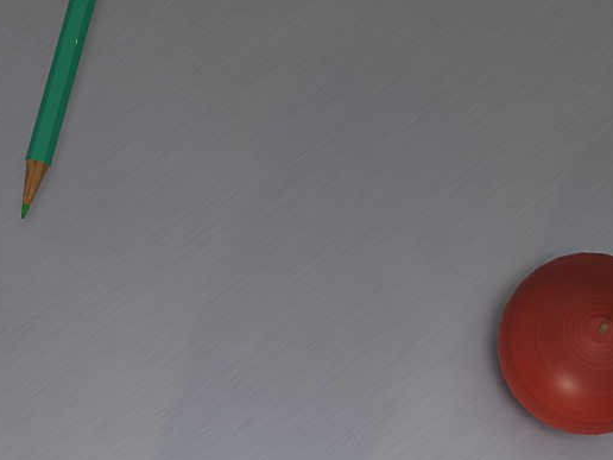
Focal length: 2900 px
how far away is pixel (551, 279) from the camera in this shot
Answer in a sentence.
Pixel (551, 279) sits about 112.9 cm away.
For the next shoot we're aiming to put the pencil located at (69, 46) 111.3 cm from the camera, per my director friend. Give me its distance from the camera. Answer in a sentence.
It's about 118.4 cm away.
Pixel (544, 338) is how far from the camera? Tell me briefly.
111.9 cm or so.
